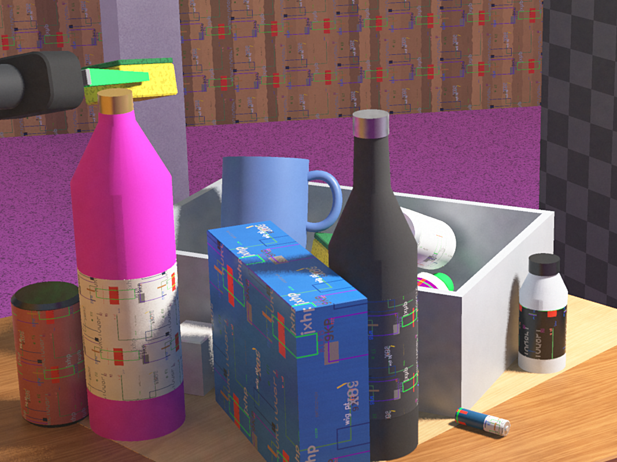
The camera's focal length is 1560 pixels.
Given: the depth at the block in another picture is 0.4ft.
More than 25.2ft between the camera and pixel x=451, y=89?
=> No.
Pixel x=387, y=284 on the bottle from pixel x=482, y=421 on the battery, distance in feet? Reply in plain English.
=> The vector from pixel x=387, y=284 on the bottle to pixel x=482, y=421 on the battery has a length of 0.6ft.
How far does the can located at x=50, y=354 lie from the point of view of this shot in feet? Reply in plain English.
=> Along the camera's viewing axis, the can located at x=50, y=354 is 4.6ft out.
